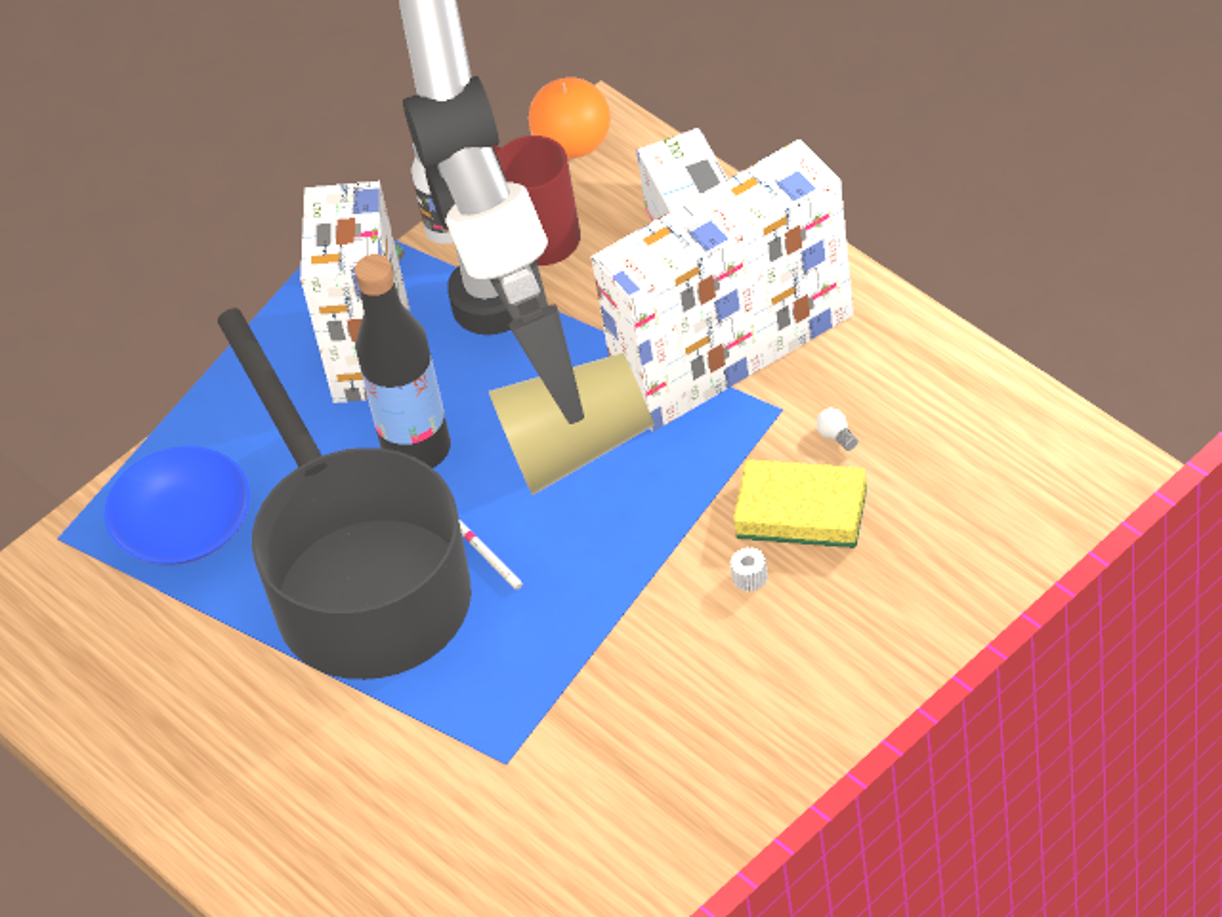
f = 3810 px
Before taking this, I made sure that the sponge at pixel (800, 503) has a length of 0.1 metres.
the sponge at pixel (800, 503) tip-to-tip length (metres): 0.1
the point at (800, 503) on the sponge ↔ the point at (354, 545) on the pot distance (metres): 0.37
